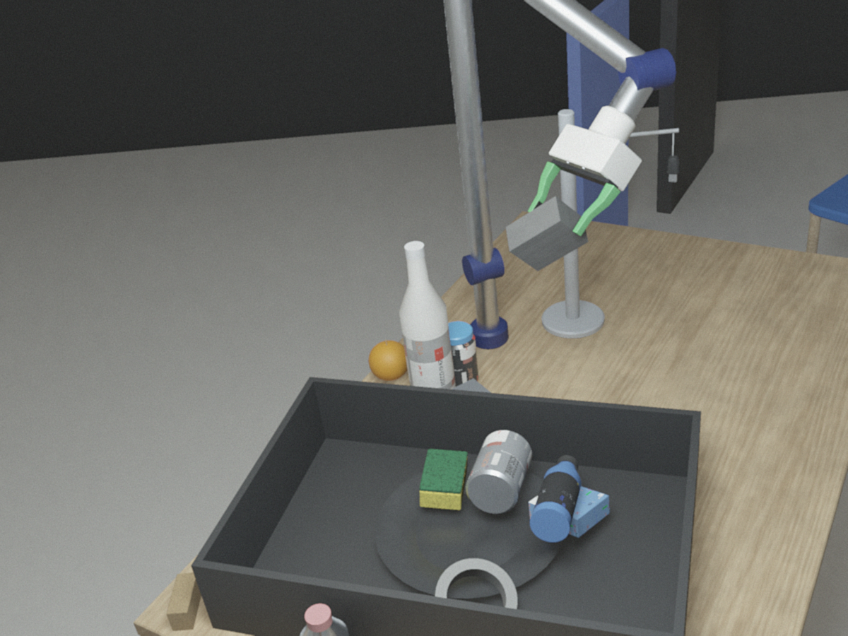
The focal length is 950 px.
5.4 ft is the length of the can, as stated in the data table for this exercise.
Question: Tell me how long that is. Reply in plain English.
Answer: That 5.4 ft doesn't fit this picture. I'd estimate 0.4 ft.

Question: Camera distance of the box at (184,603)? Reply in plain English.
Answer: Somewhere near 4.1 ft.

